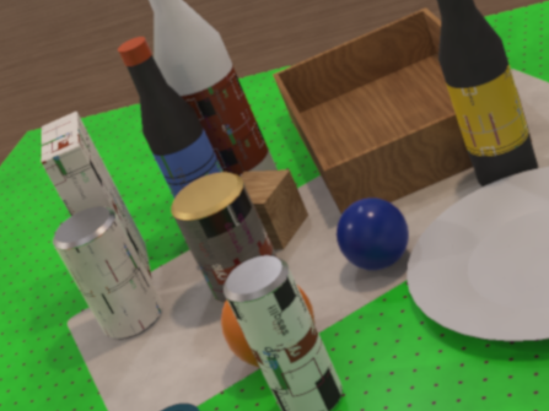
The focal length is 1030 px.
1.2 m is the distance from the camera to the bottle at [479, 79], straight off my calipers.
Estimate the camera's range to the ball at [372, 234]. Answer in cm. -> 118
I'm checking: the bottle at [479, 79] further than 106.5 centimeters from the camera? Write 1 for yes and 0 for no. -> 1
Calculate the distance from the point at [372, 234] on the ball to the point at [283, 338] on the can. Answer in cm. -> 23
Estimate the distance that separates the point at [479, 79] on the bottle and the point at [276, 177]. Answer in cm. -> 30.3
